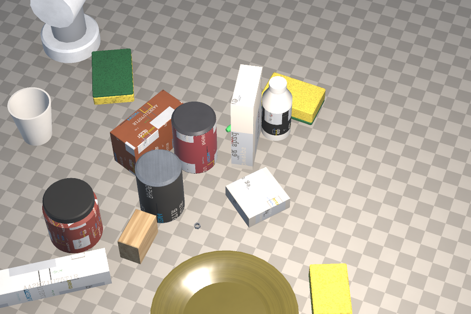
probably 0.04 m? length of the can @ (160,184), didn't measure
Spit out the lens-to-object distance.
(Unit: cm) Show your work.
Actual size ≈ 12.6 cm
Endpoints: (156, 149), (162, 223)
Size in pixels = √((162 − 156)² + (223 − 149)²) = 74 px
Focal length ≈ 950 px
Distance = focal length × actual size / size in pixels = 950 × 12.6 / 74 = 161.8 cm
